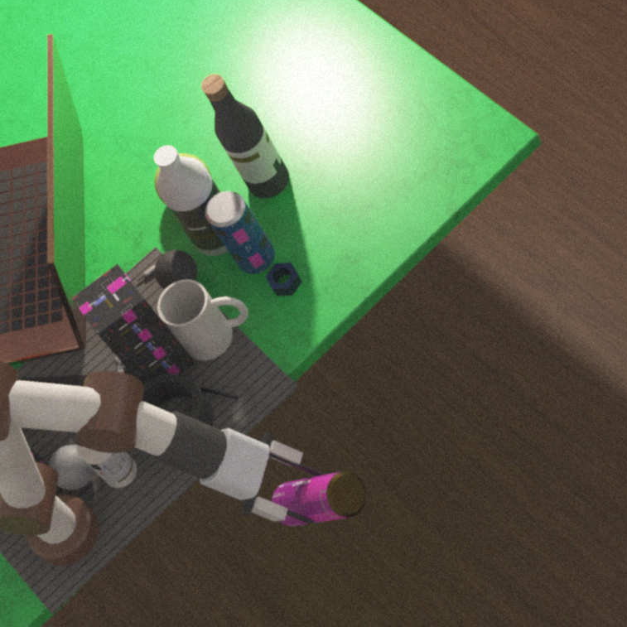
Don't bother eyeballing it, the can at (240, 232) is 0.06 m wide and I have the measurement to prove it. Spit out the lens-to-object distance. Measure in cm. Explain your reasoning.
Real size = 6.0 cm (your figure)
Opposite edges: (223, 243), (257, 221)
Apparent size = √((257 - 223)² + (243 - 221)²) = 40 px
Focal length ≈ 1830 px
Depth = focal length · real size / apparent size = 1830 · 6.0 / 40 = 274.5 cm
